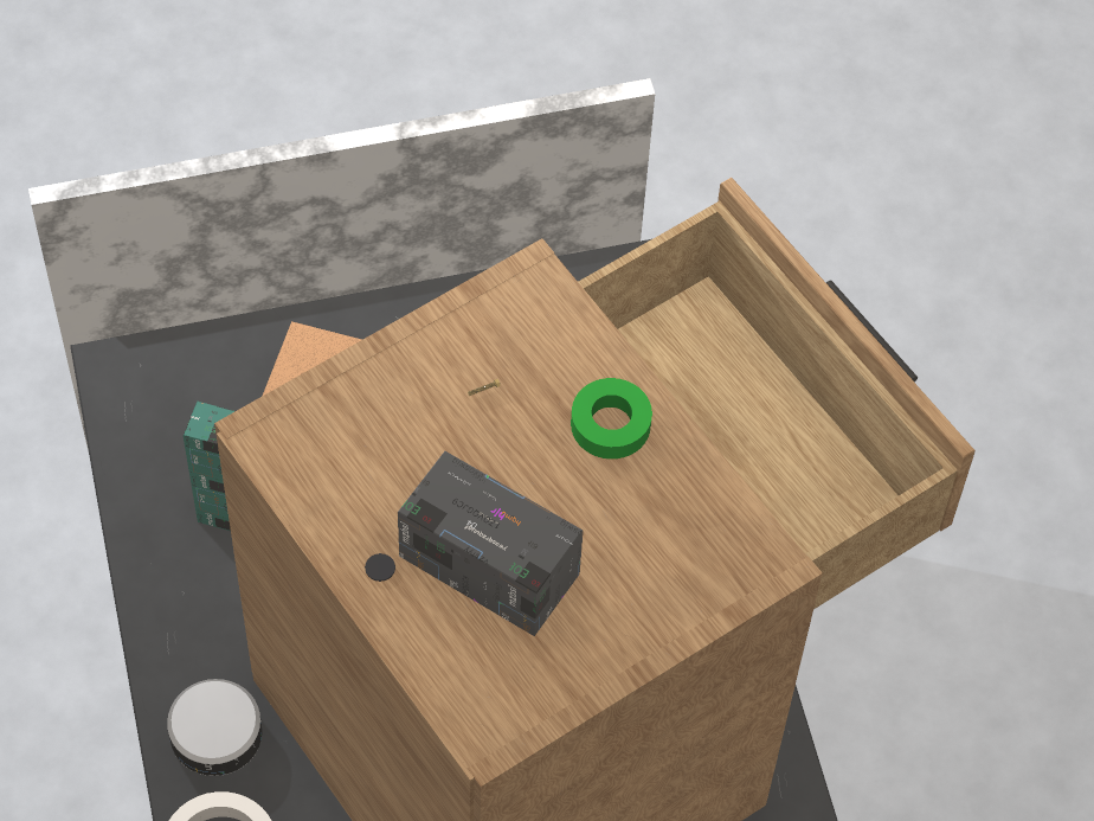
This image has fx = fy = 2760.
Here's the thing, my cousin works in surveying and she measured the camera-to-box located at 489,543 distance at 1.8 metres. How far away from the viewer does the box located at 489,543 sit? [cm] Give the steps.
Depth ~ 180.0 cm (as stated)
No estimate is needed, so the answer is 180.0 cm.
